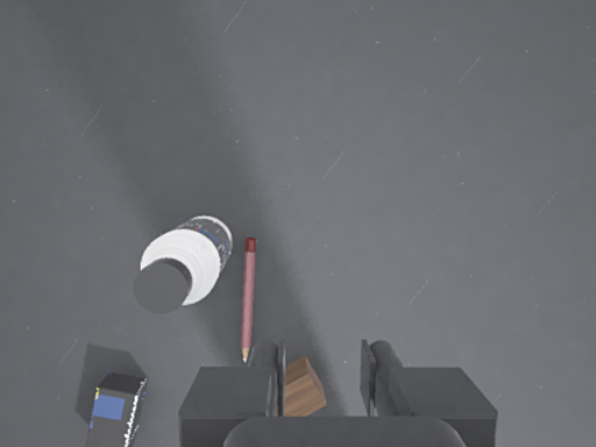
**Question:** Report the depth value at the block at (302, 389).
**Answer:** Roughly 319 mm.

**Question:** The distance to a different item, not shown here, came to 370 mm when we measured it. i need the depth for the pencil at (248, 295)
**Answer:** Roughly 327 mm.

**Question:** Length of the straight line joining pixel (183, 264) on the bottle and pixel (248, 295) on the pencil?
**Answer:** Roughly 130 mm.

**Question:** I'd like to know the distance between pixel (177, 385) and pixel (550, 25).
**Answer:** Roughly 493 mm.

